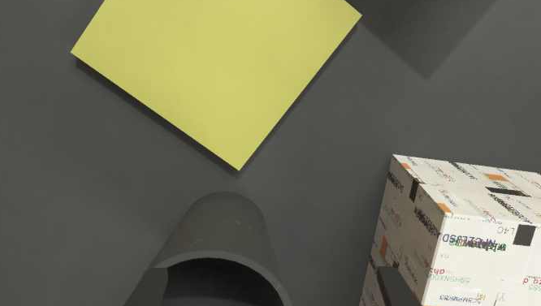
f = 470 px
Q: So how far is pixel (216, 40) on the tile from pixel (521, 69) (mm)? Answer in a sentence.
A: From pixel (216, 40) on the tile to pixel (521, 69) it is 157 mm.
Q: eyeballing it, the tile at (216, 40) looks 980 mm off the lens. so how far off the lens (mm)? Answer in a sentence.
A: Seen from the camera, the tile at (216, 40) lies at a depth of 224 mm.
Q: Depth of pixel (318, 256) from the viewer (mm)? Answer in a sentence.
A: In camera coordinates, pixel (318, 256) has a depth of 270 mm.
